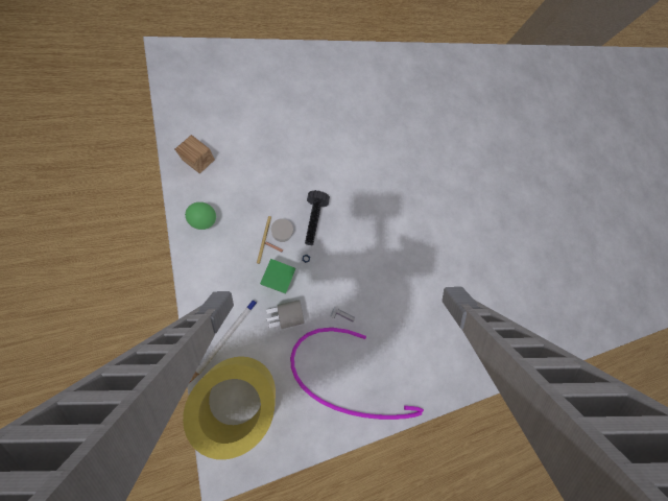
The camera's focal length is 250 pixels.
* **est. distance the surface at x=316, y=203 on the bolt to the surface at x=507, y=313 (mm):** 428
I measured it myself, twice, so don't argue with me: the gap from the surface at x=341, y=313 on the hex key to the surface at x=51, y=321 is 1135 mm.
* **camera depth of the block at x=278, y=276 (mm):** 374
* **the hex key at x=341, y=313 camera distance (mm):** 416
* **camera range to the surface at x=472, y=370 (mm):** 453
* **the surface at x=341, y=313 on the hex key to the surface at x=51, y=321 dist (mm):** 1135
